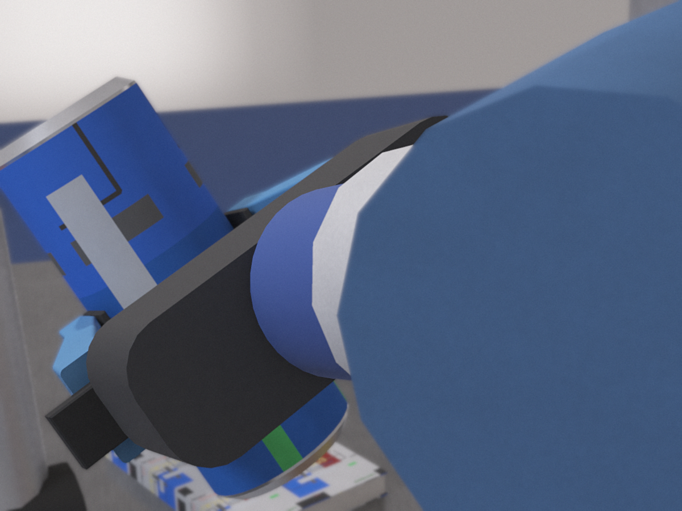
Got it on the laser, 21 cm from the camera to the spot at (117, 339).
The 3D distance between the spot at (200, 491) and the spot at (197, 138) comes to 281 cm.
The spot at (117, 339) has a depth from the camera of 21 cm.
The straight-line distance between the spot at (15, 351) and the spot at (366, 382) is 35.8 cm.
